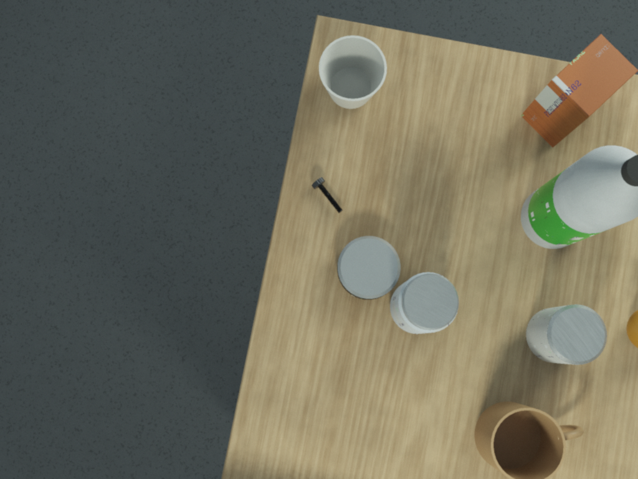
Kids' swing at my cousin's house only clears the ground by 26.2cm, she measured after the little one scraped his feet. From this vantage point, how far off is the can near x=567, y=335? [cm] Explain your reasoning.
Real span: about 7.0 cm
Opposite edges: (566, 305), (566, 363)
Span in the image = 363 - 305 = 58 px
Focal length: about 790 px
Distance from the camera = focal length * real span / span in the image = 790 * 7.0 / 58 = 95.3 cm
